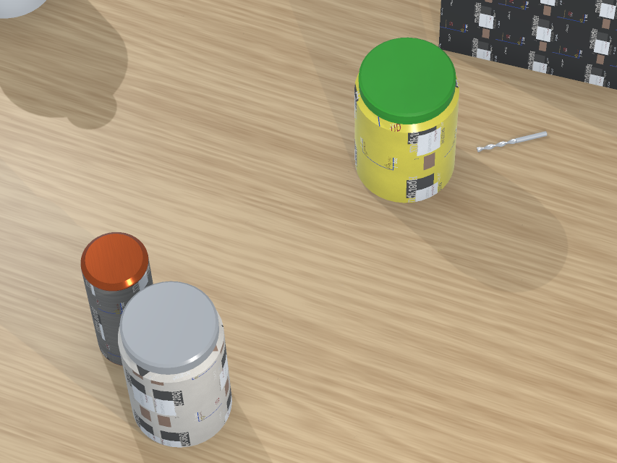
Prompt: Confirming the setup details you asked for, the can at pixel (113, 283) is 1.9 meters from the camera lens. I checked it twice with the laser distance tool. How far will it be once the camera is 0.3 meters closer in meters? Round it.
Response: 1.6 meters

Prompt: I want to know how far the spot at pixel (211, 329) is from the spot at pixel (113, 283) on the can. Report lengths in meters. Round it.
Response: 0.1 meters

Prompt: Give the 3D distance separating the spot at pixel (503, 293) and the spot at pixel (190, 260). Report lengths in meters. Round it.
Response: 0.3 meters

